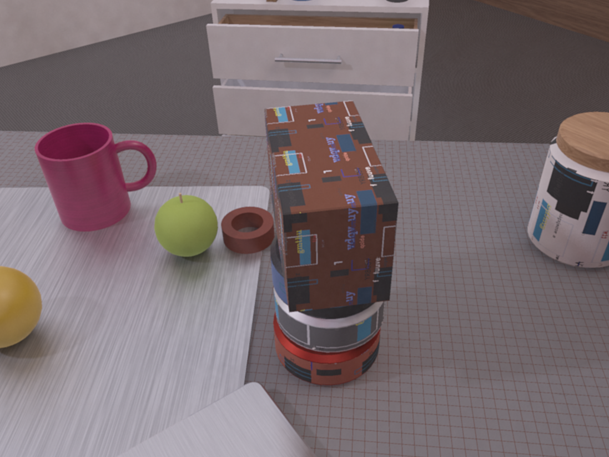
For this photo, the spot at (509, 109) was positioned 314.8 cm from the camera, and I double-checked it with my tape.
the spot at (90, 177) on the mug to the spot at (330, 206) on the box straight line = 38.4 cm
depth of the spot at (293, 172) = 39.5 cm
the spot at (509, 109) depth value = 314.8 cm
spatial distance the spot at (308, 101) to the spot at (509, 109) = 178.9 cm
